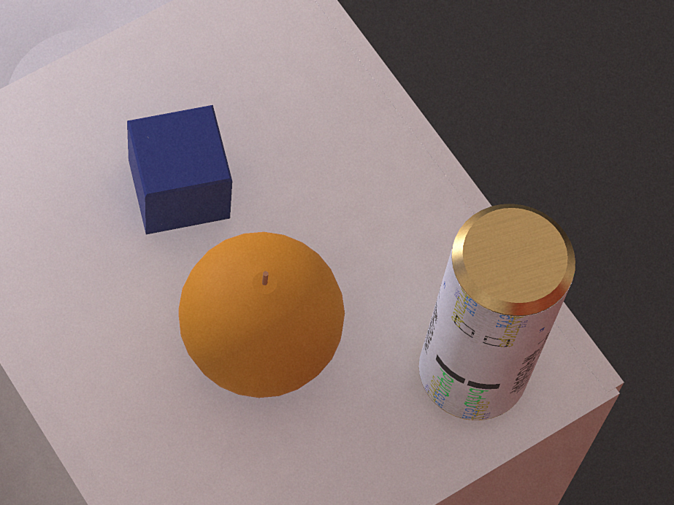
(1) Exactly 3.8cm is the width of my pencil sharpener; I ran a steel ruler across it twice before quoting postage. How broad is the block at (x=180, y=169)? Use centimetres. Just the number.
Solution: 4.6
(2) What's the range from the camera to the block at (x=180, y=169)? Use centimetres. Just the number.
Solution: 98.1
